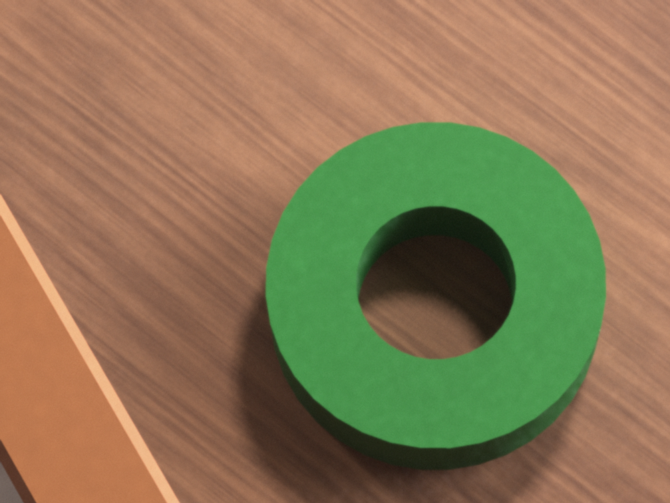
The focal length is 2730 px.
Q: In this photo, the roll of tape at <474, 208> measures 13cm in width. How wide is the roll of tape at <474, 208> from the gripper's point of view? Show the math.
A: True span ~ 13.0 cm (as stated)
No estimate is needed, so the answer is 13.0 cm.
